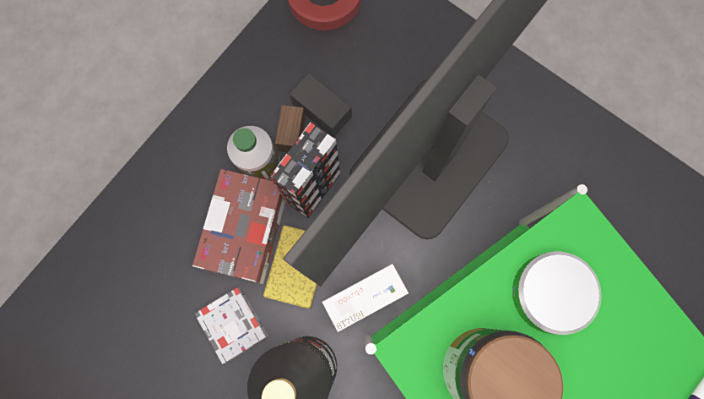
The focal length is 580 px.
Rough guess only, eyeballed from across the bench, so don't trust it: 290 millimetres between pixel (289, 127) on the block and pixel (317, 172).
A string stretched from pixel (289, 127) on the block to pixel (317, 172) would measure 153 millimetres.
